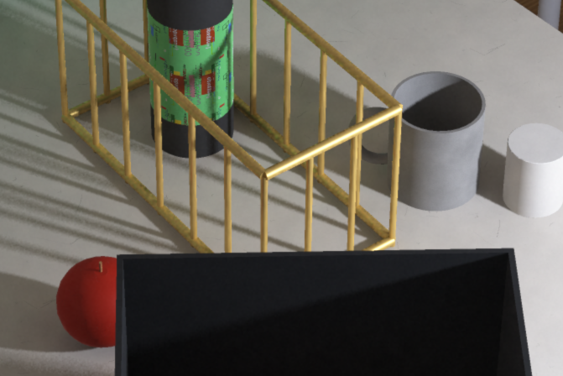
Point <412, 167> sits 230 cm from the camera.
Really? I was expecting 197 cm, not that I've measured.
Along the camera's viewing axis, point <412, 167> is 230 cm out.
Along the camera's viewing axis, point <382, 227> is 229 cm out.
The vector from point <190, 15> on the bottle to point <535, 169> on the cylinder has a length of 33 cm.
